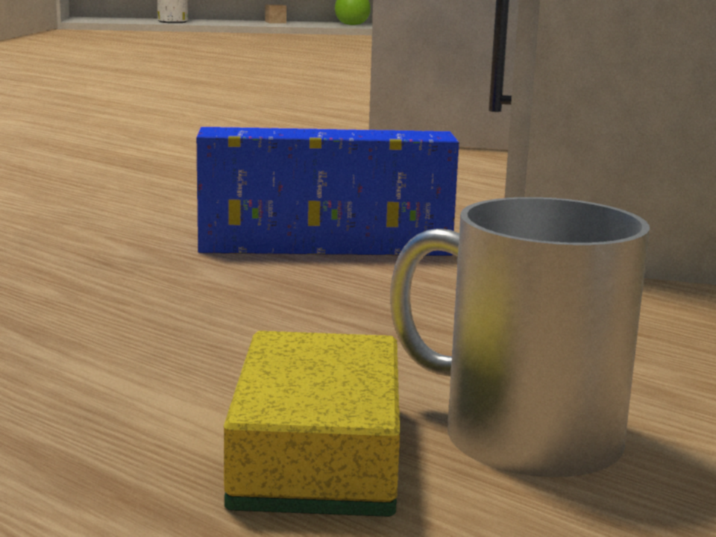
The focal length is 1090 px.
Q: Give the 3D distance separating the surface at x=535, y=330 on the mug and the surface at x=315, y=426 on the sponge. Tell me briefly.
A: Roughly 10 cm.
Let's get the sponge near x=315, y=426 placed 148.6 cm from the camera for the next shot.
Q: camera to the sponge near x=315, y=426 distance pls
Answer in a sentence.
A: That's 41.9 cm.
